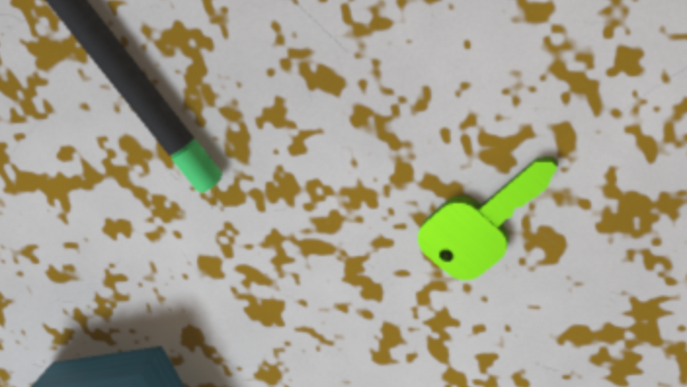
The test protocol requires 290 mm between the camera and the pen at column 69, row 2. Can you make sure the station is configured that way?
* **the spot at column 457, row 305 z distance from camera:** 252 mm.
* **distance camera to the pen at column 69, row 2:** 233 mm.
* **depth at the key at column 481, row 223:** 232 mm.
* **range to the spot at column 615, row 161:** 216 mm.
